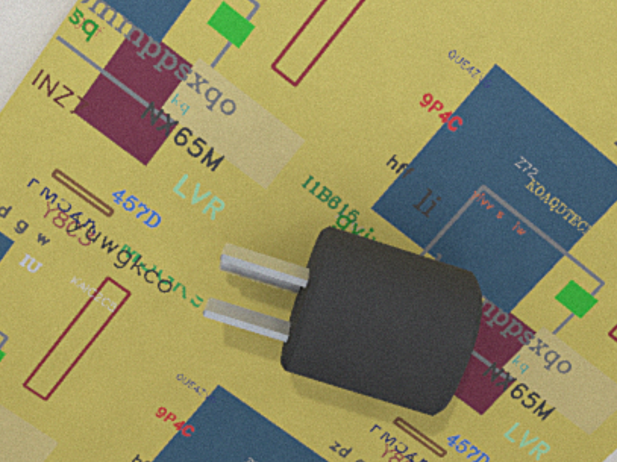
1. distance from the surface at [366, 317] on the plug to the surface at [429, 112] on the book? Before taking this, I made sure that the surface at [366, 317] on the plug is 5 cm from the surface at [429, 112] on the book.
5 cm.
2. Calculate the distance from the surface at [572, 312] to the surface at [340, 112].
7 cm.
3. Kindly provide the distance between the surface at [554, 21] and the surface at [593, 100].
2 cm.
